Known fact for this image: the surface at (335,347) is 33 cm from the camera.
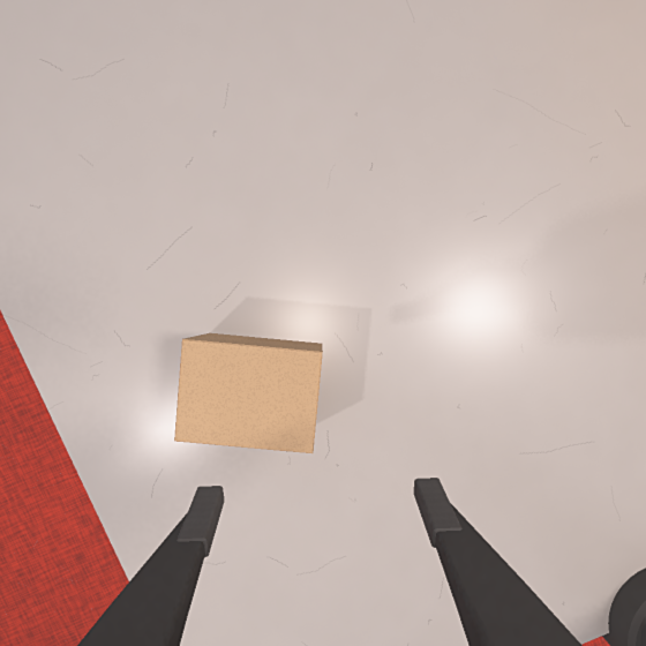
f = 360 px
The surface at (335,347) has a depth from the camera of 33 cm.
